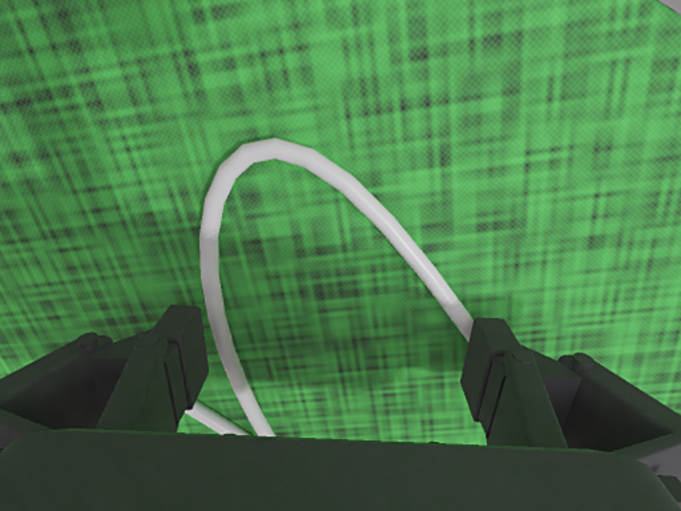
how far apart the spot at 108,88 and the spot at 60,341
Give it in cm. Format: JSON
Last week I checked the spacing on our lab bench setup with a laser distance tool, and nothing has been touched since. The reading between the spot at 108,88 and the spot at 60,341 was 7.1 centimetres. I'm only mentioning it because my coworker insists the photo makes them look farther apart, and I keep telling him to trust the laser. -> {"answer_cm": 7.1}
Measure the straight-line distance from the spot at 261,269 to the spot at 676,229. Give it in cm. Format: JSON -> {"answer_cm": 9.4}
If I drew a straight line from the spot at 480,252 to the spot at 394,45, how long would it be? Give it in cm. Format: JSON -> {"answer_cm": 4.8}
